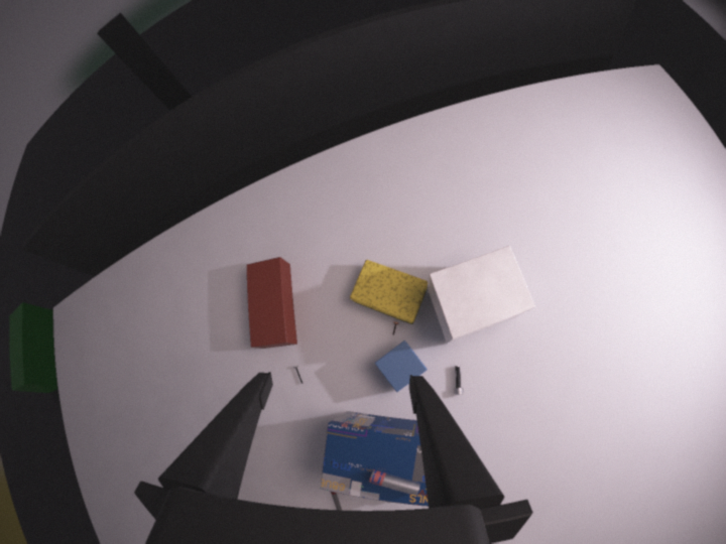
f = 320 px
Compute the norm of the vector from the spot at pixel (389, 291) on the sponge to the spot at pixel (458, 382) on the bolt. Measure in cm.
Close to 14.4 centimetres.
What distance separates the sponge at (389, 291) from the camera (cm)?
It's about 40.4 centimetres away.
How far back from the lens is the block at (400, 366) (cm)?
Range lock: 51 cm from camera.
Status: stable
The depth is 51 centimetres.
